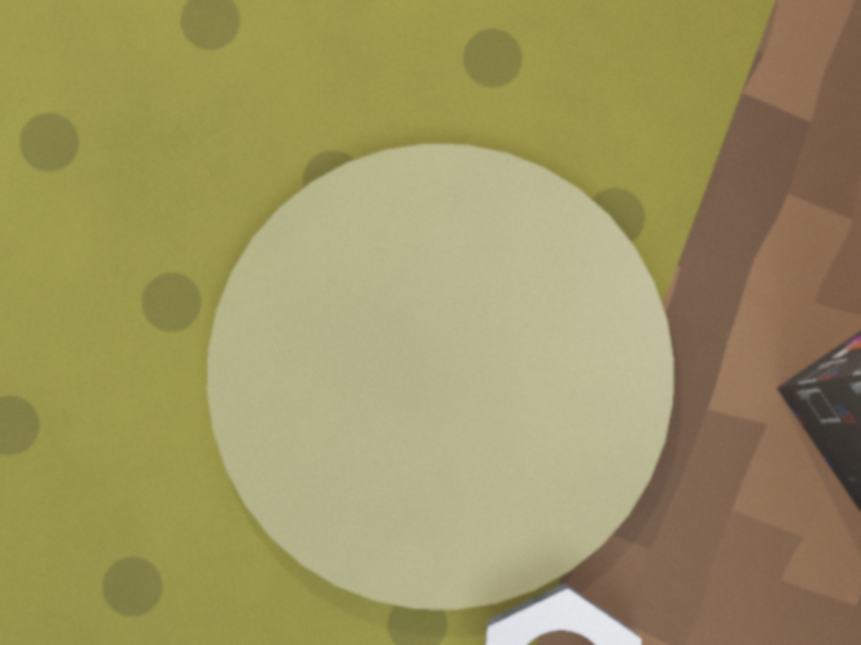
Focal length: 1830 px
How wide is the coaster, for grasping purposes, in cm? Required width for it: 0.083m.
10.1cm
